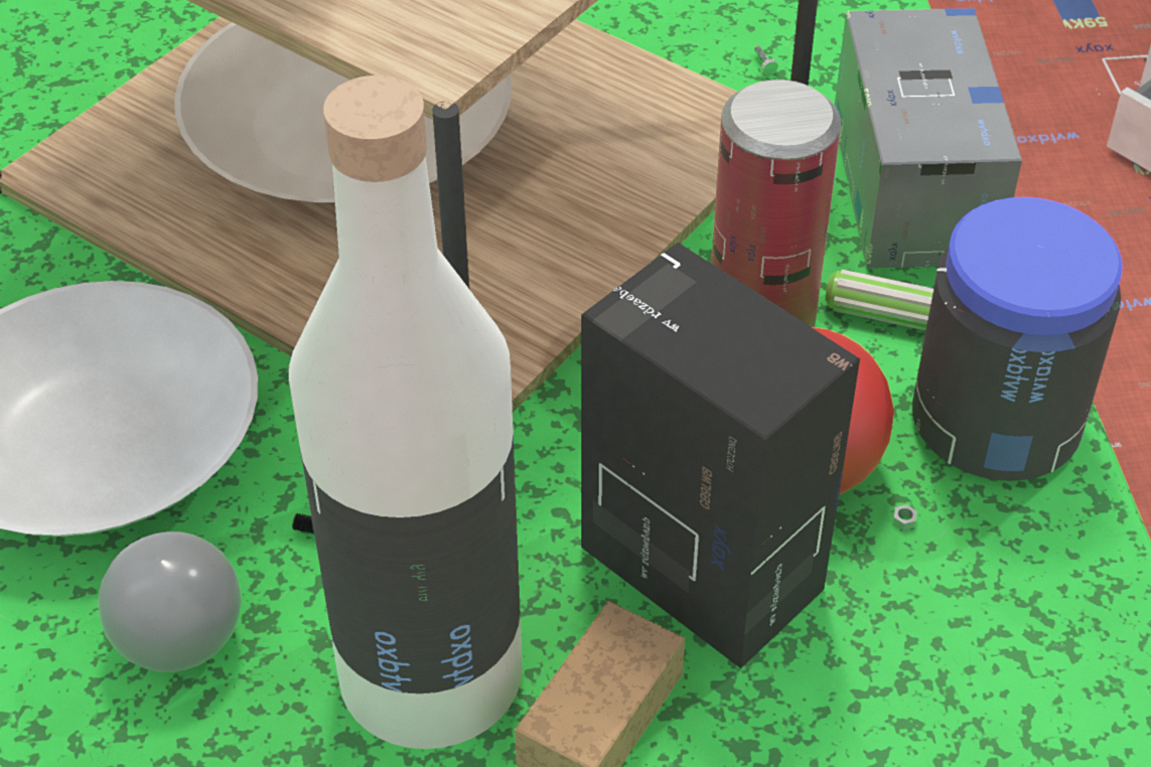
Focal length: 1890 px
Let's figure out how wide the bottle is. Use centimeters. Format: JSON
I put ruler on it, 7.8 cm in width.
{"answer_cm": 7.8}
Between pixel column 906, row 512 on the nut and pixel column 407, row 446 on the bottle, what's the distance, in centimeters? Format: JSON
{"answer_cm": 31.7}
